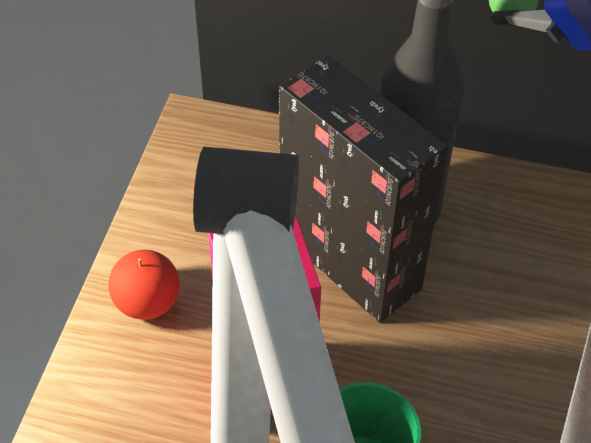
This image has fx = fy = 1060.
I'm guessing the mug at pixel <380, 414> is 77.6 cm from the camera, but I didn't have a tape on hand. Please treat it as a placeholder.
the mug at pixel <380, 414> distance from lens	90.9 cm
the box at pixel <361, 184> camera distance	90.6 cm
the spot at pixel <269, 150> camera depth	116.4 cm
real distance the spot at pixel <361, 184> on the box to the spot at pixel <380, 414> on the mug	19.8 cm
